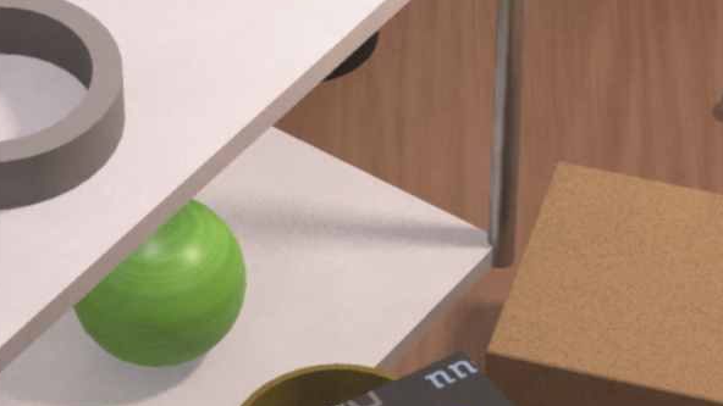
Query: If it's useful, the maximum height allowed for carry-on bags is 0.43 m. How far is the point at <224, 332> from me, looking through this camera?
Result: 1.48 m
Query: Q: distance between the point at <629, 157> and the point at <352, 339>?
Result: 0.18 m
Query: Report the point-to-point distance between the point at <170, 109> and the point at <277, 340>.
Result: 0.22 m
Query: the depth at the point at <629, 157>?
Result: 1.61 m
